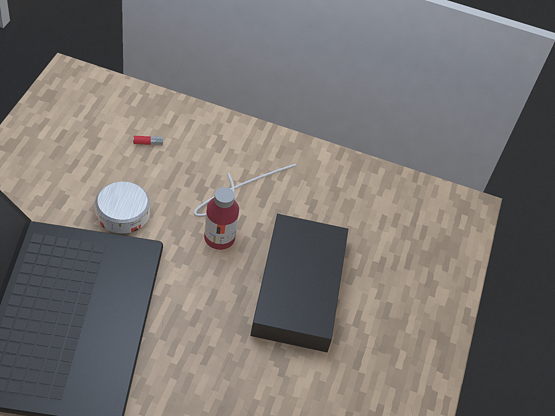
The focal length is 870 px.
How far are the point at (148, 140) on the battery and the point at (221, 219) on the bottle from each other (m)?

roughly 0.25m

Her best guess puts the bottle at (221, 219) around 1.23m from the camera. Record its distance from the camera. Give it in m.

roughly 1.31m

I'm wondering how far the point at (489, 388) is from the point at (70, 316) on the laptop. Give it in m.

roughly 1.4m

